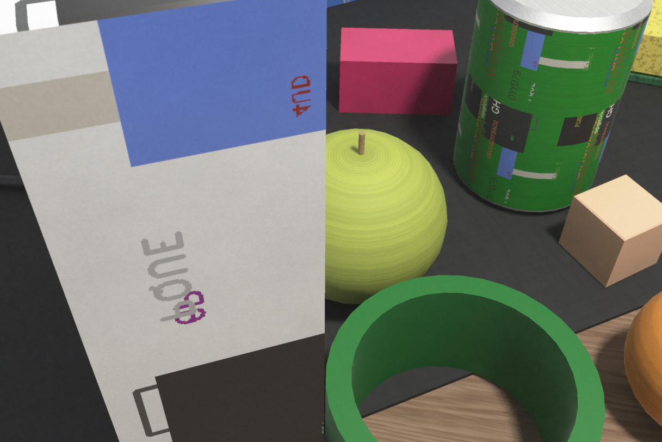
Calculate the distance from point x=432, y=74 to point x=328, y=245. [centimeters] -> 16.7 centimeters
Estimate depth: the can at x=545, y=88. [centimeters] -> 32.6 centimeters
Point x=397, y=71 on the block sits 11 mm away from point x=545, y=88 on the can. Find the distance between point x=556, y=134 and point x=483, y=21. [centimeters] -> 6.1 centimeters
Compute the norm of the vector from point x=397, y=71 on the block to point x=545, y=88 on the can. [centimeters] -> I think there's been a mix-up: it looks like 11.2 centimeters, not 11 mm.
